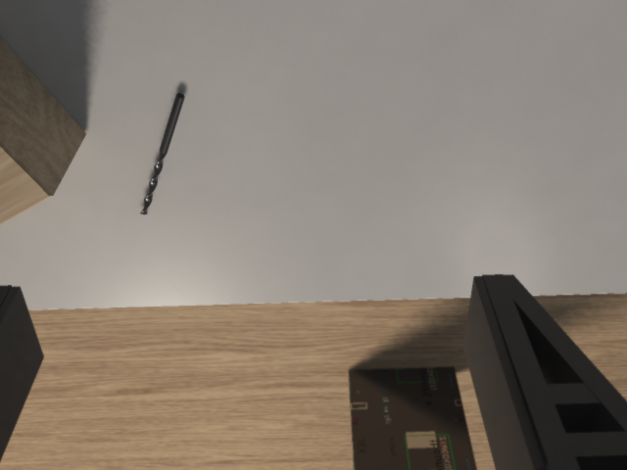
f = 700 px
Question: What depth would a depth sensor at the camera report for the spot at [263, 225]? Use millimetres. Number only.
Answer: 279

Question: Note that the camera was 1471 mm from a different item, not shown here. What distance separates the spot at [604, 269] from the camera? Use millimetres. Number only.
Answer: 294

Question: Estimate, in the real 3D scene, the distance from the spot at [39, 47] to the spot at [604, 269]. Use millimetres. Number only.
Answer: 236

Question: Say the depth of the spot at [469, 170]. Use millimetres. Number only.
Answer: 264

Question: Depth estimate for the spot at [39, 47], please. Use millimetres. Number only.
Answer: 236

